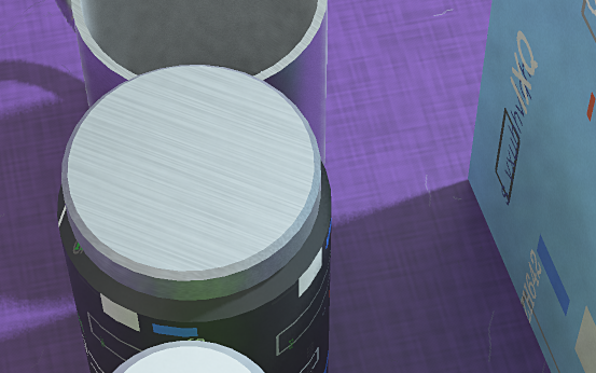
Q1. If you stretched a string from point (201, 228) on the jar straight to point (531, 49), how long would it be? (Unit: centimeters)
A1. 12.4 cm

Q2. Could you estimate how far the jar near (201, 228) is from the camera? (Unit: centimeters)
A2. 51.7 cm

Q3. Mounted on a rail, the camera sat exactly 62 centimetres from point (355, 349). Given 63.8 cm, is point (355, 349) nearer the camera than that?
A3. yes

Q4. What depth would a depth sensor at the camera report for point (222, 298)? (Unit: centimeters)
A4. 50.3 cm

